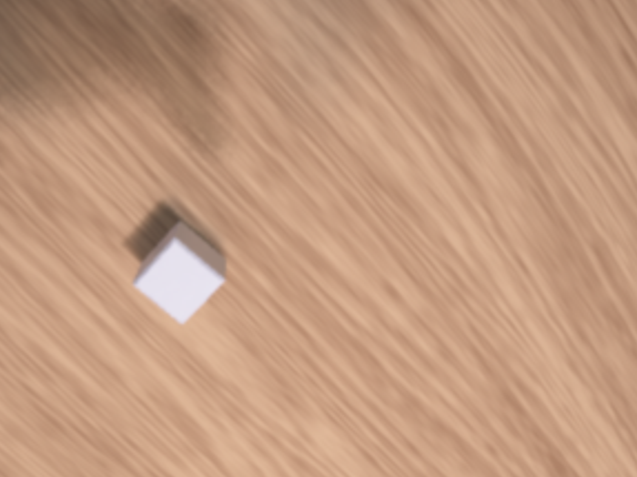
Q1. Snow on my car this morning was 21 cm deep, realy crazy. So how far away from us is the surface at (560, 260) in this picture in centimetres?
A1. 30.6 cm

